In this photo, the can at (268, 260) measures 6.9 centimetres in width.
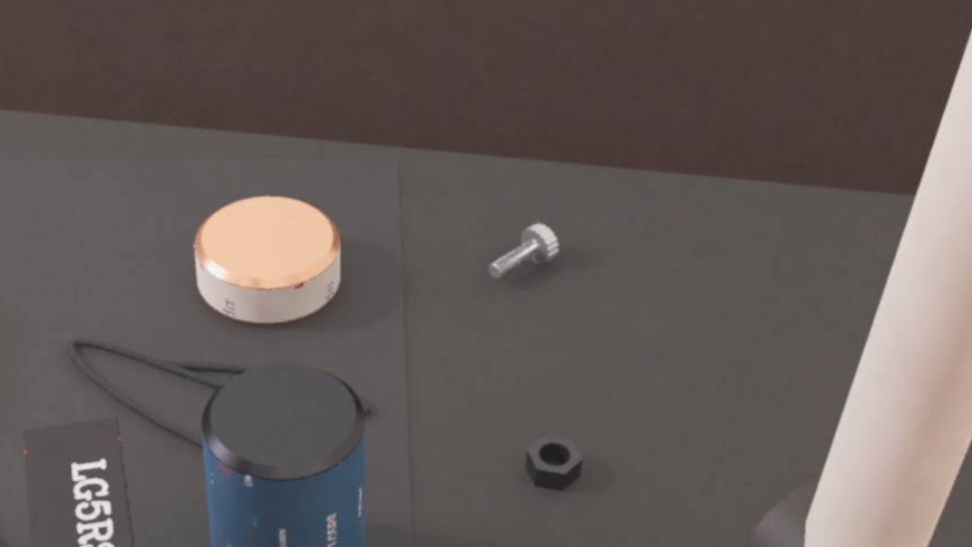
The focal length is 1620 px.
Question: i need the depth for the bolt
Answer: 82.4 centimetres

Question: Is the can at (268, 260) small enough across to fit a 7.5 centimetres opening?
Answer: yep

